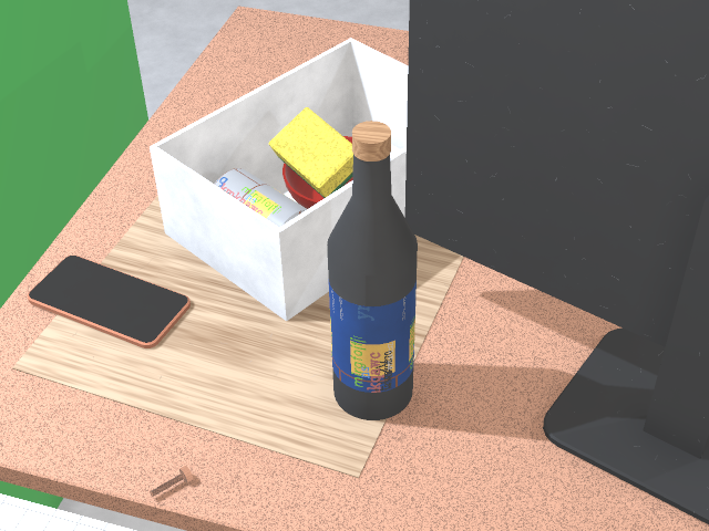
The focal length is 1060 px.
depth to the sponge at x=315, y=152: 1.154 m
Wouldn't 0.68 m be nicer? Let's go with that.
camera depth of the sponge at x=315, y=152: 1.154 m
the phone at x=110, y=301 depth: 1.097 m
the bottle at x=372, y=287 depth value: 0.869 m
